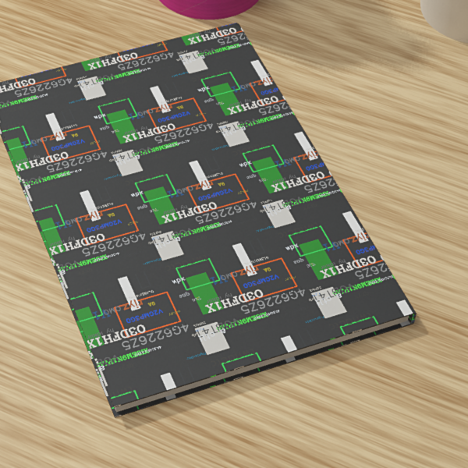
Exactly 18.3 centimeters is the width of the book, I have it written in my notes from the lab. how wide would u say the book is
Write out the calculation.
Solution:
Real size = 18.3 cm, as given
There's nothing to calculate: the width is 18.3 cm.
